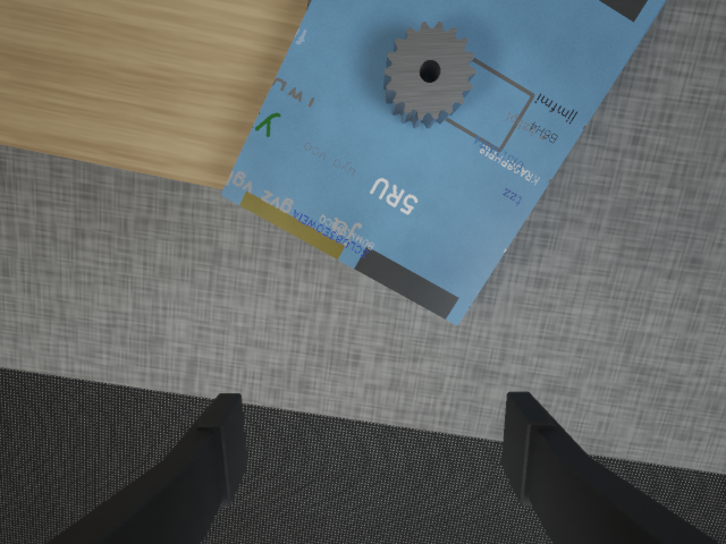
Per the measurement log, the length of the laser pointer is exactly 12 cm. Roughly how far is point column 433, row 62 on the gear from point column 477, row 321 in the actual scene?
13.3 cm
